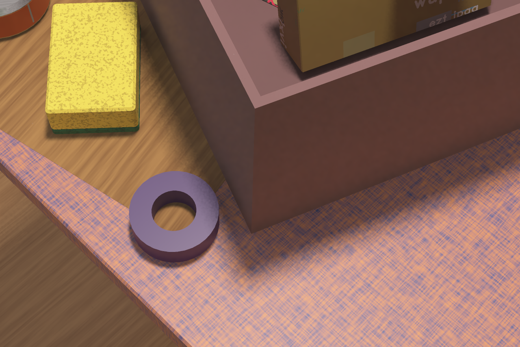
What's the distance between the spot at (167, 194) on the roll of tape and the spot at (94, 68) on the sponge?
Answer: They're about 4.5 inches apart.
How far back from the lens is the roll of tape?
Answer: Somewhere near 25.6 inches.
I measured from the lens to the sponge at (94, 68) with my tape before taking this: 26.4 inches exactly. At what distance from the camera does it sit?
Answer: Depth: 26.4 inches.
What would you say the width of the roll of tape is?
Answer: 2.5 inches wide.
